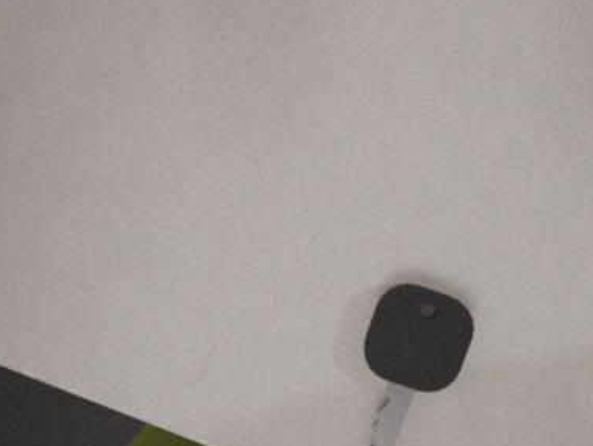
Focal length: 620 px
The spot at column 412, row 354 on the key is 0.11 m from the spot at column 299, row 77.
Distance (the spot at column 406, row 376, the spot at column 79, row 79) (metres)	0.162
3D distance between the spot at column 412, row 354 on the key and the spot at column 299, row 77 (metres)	0.11
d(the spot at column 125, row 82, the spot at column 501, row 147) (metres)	0.139
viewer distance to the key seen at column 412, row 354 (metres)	0.229
